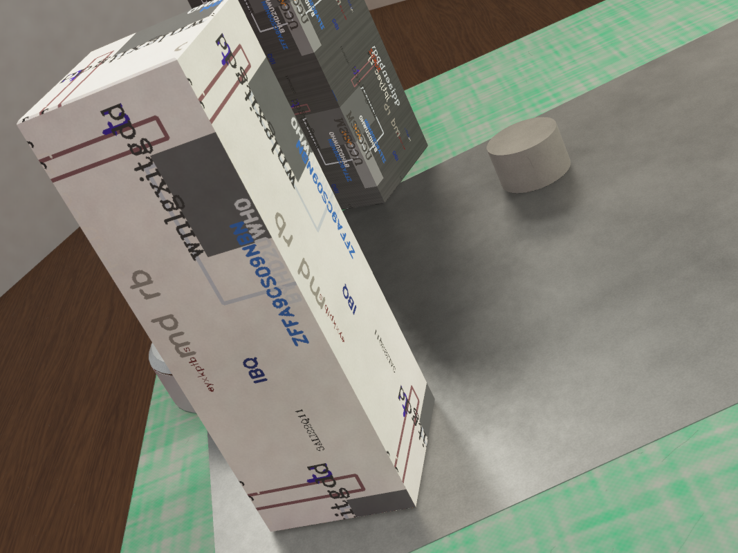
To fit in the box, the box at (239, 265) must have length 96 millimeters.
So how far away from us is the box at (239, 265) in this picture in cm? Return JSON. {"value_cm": 35.9}
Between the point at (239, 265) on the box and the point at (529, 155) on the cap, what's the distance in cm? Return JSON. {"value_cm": 26.6}
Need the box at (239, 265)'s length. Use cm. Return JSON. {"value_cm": 20.8}
